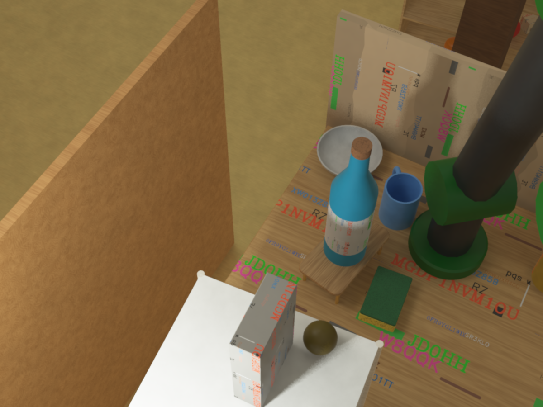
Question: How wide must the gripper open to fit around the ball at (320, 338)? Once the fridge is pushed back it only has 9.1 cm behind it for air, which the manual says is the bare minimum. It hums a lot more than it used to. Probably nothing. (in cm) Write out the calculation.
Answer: Distance from the camera ≈ 98.2 cm
Edges: (307, 325), (332, 349)
Size in pixels = sqrt((332 - 307)^2 + (349 - 325)^2) = 35 px
Focal length ≈ 760 px
Actual size = distance from the camera * size in pixels / focal length = 98.2 * 35 / 760 = 4.5 cm
